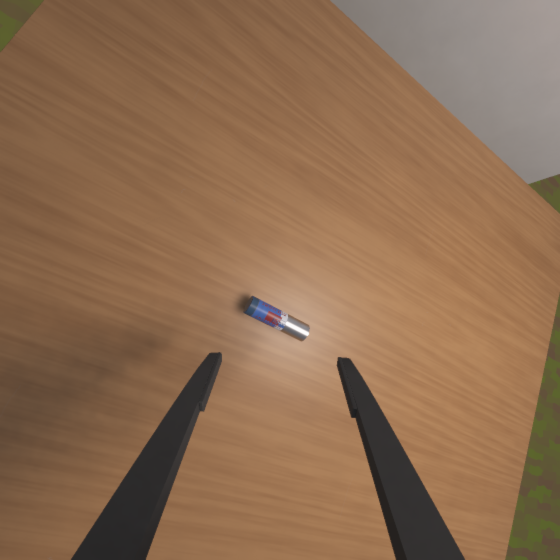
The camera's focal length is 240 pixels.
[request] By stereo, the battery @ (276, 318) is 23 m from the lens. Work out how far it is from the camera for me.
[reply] Roughly 22.8cm. The 23 m figure must have the wrong number or unit.
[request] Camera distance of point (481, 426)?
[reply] Around 33.5cm
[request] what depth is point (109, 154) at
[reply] Around 20.6cm
